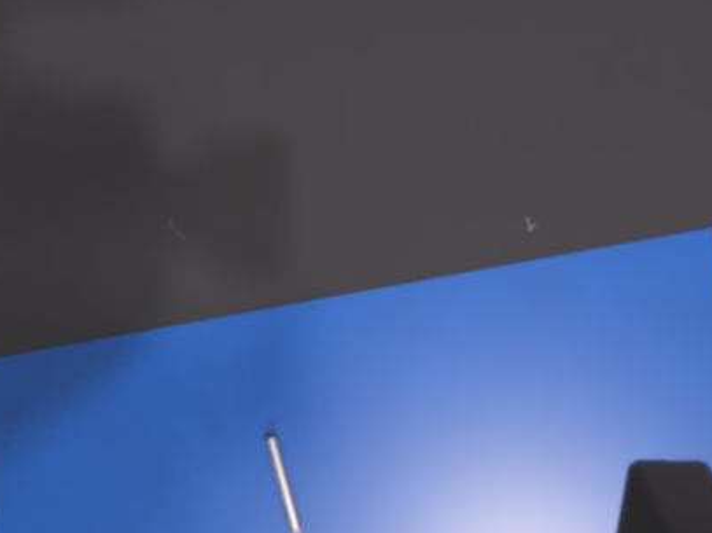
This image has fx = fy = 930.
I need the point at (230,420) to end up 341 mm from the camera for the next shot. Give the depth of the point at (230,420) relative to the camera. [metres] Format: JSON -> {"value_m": 0.268}
